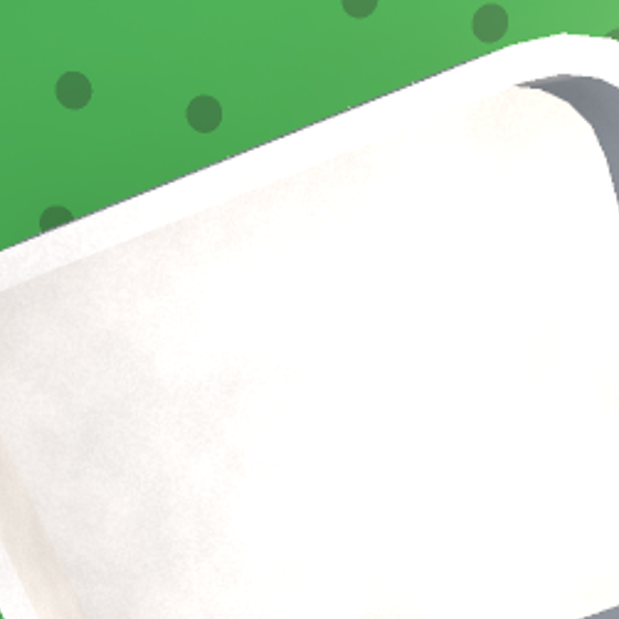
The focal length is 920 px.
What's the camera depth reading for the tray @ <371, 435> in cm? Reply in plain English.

21 centimeters, roughly.

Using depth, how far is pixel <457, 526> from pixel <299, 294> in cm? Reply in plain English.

approx 6.7 centimeters

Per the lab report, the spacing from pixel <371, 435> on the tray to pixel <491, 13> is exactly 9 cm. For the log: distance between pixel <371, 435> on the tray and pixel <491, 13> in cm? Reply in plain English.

9 centimeters

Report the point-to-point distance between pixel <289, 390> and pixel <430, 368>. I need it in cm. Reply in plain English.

It comes to 3.1 centimeters.

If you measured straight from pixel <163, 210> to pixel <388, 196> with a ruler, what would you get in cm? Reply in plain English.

5.4 centimeters

